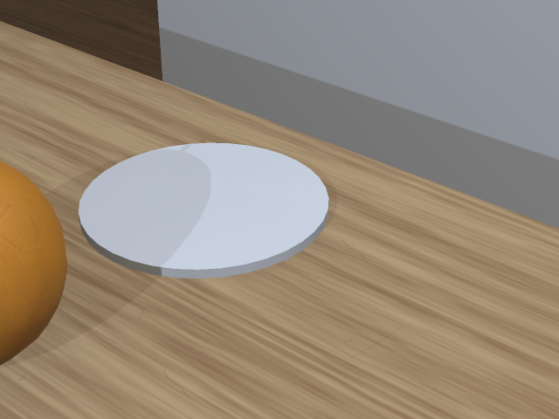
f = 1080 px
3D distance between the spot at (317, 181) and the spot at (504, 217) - 7.9 centimetres.
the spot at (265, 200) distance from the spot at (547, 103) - 41.9 centimetres.
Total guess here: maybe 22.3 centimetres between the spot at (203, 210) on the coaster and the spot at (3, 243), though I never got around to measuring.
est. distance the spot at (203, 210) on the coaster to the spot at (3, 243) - 12.5 centimetres.
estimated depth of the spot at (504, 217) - 43.4 centimetres.
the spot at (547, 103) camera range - 79.8 centimetres.
